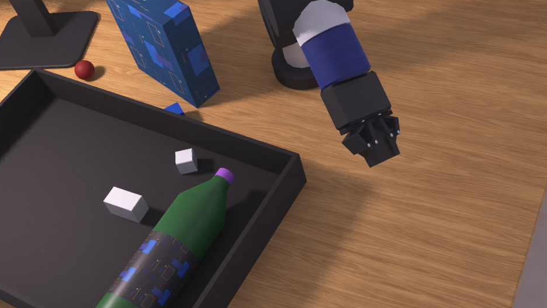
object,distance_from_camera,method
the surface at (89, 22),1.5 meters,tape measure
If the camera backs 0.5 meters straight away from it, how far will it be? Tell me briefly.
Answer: That would be 2 meters.
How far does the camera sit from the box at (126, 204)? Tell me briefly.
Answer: 1.147 meters.
